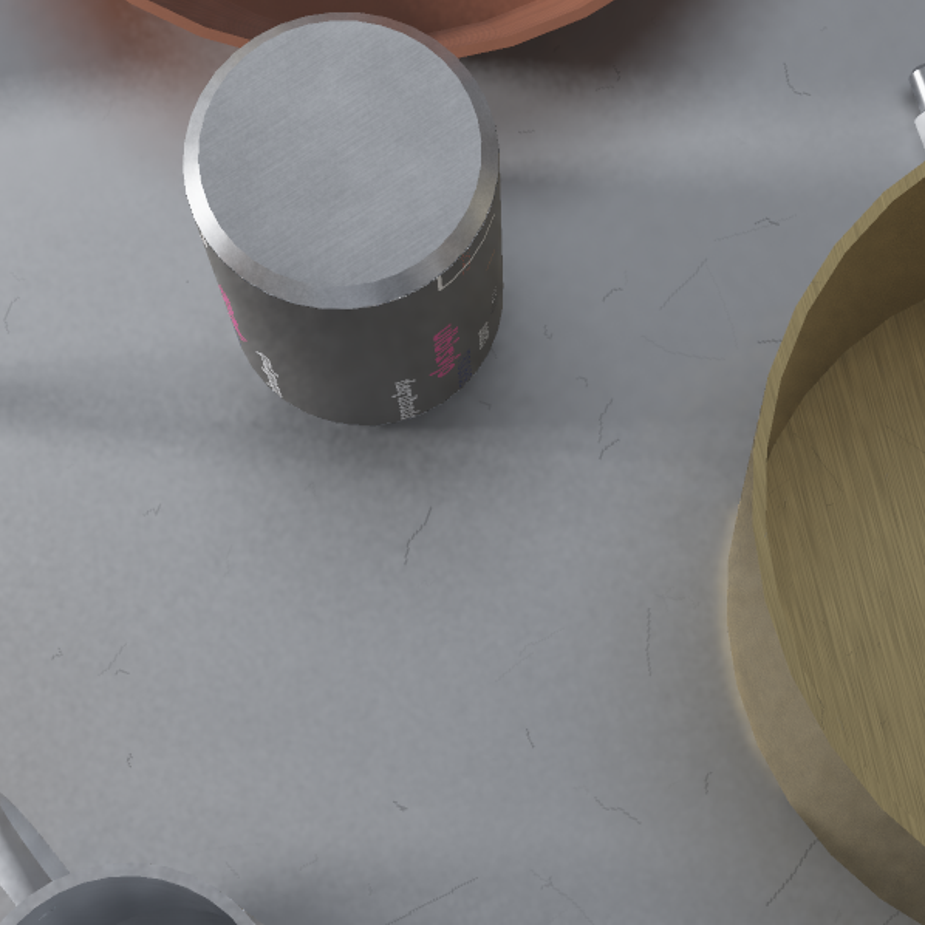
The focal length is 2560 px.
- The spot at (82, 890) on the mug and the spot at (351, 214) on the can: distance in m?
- about 0.166 m
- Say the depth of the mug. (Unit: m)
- about 0.582 m
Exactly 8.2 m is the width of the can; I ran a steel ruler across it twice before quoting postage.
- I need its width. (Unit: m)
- 8.2 m can't be right. It looks like about 0.07 m.
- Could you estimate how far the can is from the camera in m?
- about 0.592 m
